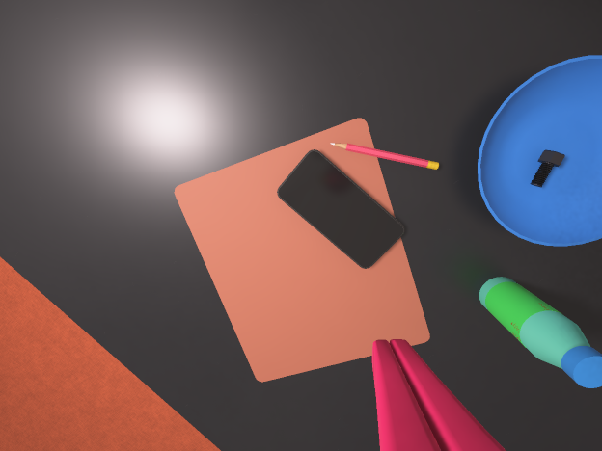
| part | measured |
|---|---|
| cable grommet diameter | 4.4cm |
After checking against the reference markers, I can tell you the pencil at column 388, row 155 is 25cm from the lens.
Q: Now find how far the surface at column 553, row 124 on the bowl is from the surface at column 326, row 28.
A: 19.3cm.
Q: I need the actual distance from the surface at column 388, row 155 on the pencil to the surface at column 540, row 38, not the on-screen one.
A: 13.7cm.
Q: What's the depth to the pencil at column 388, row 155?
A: 25cm.
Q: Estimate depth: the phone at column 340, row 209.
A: 26.4cm.
